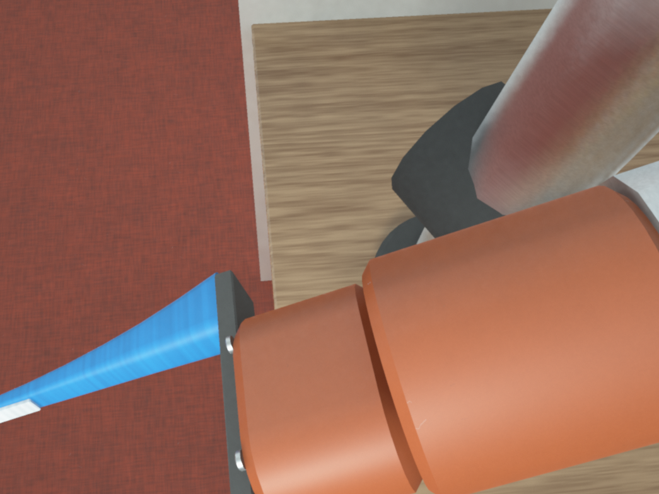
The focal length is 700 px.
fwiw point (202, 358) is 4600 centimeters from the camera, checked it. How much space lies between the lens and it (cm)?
About 21.6 centimeters, going by the photo. Is 4600 centimeters a typo?
